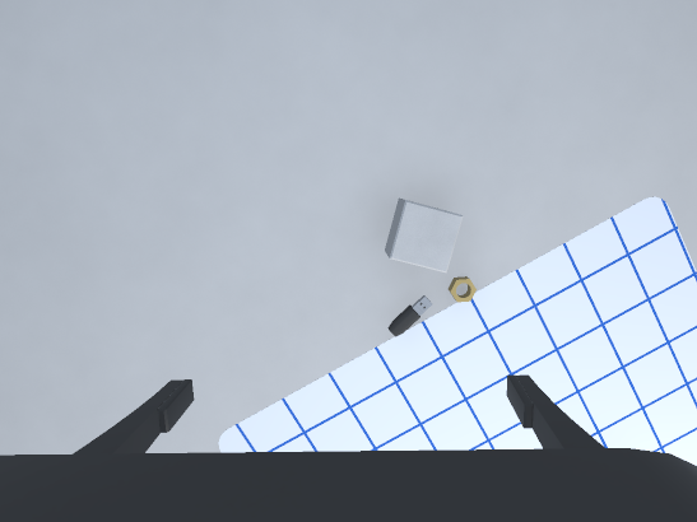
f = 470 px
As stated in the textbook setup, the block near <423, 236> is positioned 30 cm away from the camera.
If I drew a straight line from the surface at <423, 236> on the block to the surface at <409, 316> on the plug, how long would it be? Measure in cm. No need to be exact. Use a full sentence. In the real scene, the surface at <423, 236> on the block and the surface at <409, 316> on the plug are separated by 7 cm, point to point.
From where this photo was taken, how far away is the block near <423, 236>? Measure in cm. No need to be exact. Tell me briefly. The block near <423, 236> is at a depth of 30 cm.
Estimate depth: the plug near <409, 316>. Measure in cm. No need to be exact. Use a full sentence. The range from the camera to the plug near <409, 316> is 34 cm.
